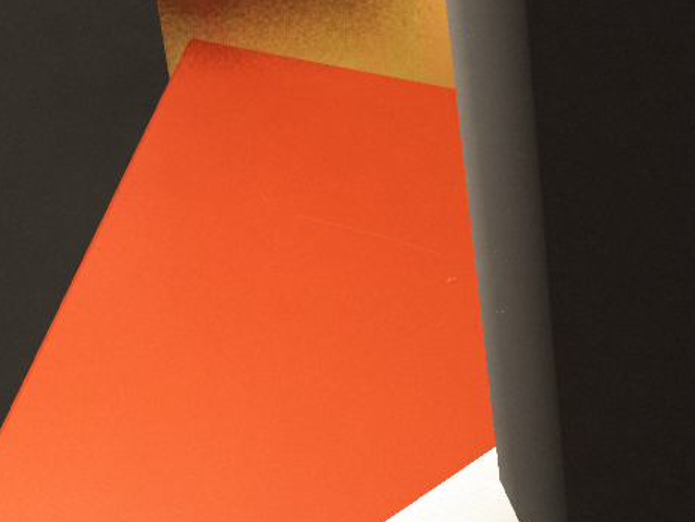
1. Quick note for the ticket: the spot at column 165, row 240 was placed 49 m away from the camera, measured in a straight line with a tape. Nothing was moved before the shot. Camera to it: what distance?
49 m can't be right. It looks like about 0.795 m.
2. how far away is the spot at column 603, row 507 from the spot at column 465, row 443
0.304 m.
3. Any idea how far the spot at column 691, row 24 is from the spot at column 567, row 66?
0.021 m.
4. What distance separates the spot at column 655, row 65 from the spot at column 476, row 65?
0.034 m.
